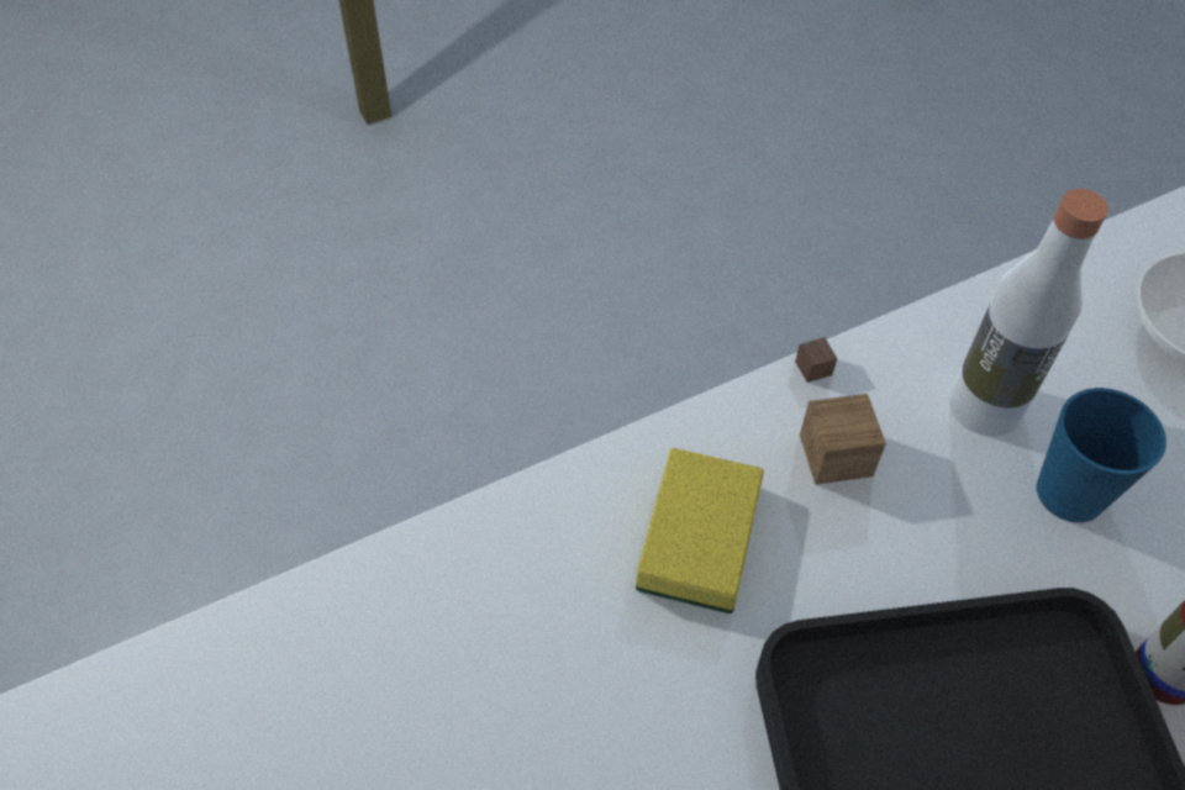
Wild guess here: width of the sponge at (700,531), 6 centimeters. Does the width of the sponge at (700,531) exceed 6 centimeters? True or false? true
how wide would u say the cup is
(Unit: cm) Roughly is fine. 7 centimeters
